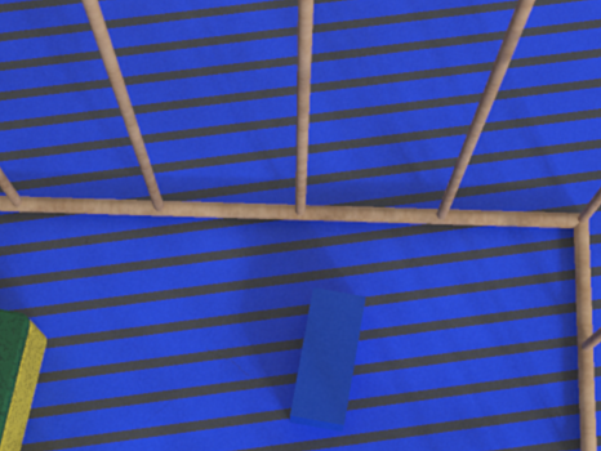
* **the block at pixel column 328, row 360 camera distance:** 16.8 inches
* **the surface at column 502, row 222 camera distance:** 17.9 inches
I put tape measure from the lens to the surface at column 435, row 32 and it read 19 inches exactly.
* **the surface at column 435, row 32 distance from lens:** 19 inches
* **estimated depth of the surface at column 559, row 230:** 18.2 inches
